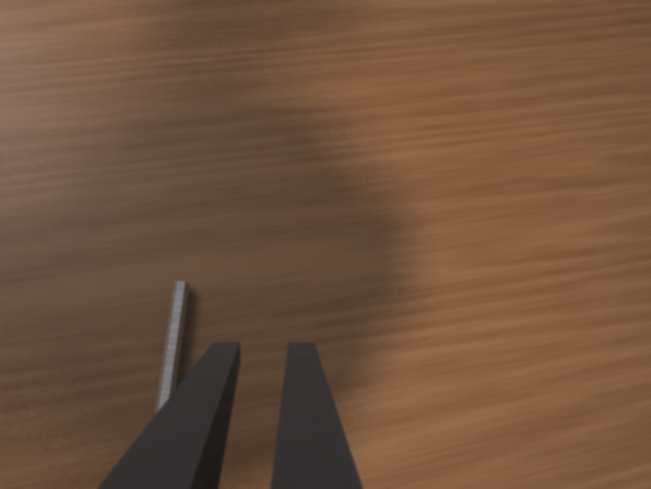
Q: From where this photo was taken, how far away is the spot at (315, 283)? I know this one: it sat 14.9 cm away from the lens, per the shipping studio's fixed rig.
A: 14.9 cm.
